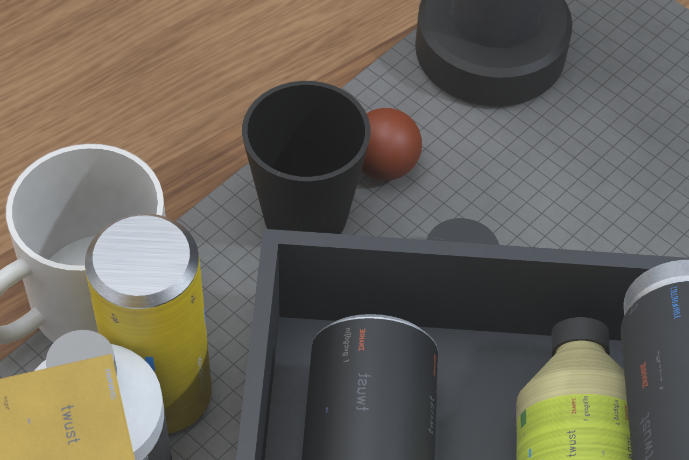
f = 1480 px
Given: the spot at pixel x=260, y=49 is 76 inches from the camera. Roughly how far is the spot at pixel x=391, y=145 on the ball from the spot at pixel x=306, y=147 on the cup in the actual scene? 1.8 inches.
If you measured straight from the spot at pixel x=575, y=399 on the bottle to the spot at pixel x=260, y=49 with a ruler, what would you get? 51.9 inches.
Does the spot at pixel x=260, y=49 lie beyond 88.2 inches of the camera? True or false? False.
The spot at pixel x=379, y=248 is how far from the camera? 27.7 inches.
